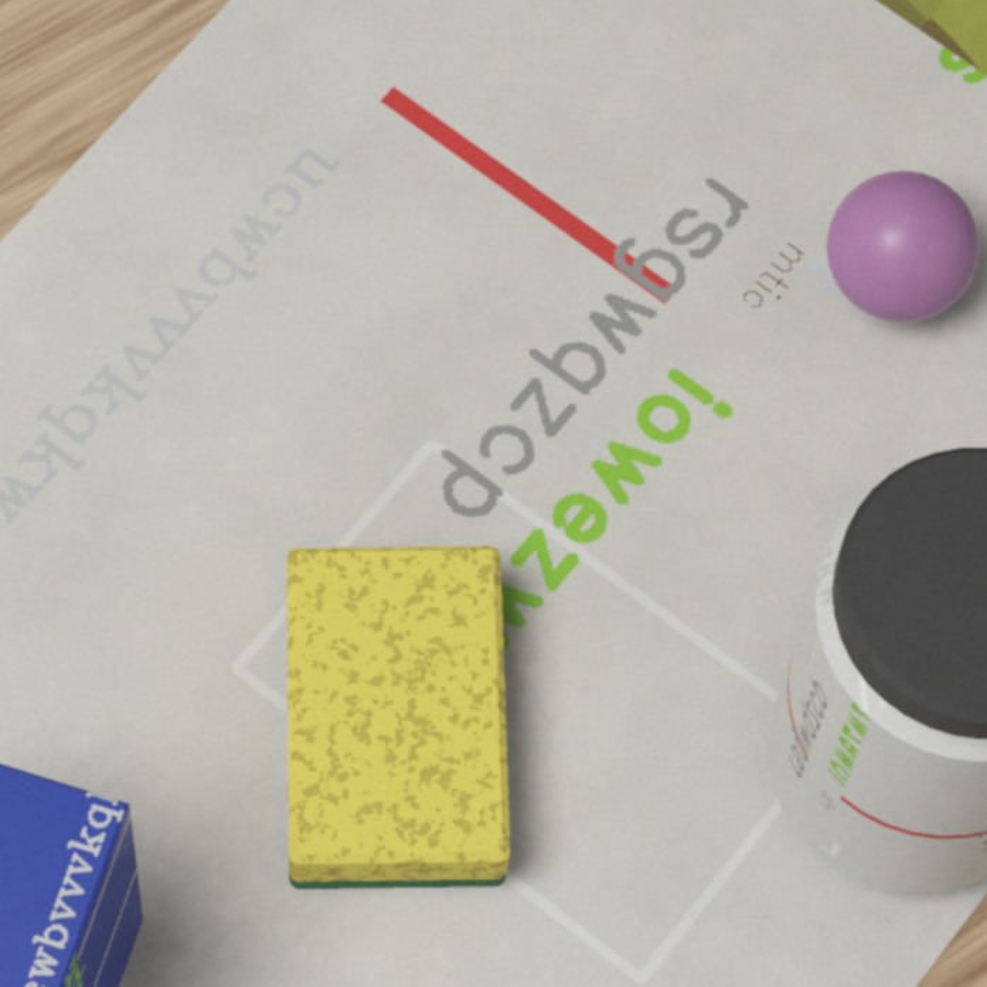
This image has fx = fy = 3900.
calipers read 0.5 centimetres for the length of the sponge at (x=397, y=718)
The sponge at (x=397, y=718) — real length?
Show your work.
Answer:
0.5 centimetres can't be right, so I'll go by the picture.
Depth ≈ 103.5 cm
Edges: (395, 547), (399, 886)
Size in pixels = sqrt((399 - 395)^2 + (886 - 547)^2) = 339 px
Real size = depth * size in pixels / focal length = 103.5 * 339 / 3900 = 9.0 cm
